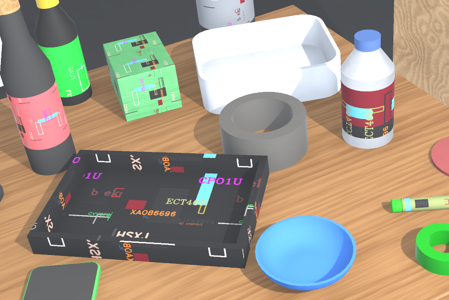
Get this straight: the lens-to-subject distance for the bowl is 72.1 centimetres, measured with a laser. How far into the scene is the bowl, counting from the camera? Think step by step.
Depth = 72.1 cm (given)
There's nothing to calculate: the depth is 72.1 cm.
